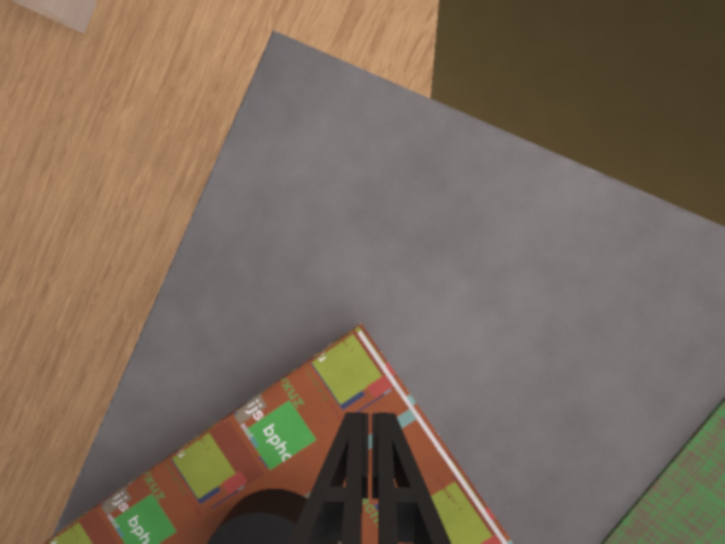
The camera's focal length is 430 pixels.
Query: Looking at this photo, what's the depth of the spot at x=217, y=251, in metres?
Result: Roughly 0.201m.
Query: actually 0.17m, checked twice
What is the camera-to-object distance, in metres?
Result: 0.17m.
